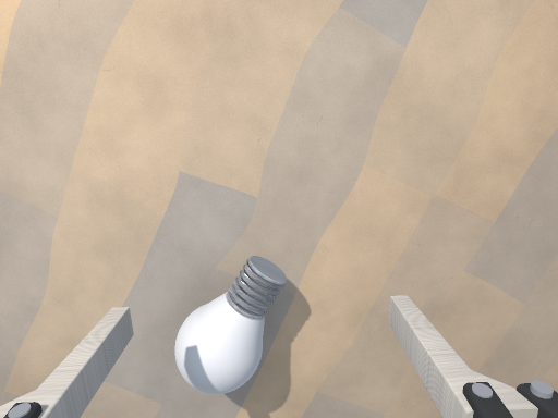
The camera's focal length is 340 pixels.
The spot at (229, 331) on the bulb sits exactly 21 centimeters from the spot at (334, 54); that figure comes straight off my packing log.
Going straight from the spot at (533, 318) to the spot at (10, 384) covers 46.9 centimeters.
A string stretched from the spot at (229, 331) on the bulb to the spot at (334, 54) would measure 21 centimeters.
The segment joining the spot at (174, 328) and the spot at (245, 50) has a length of 23.2 centimeters.
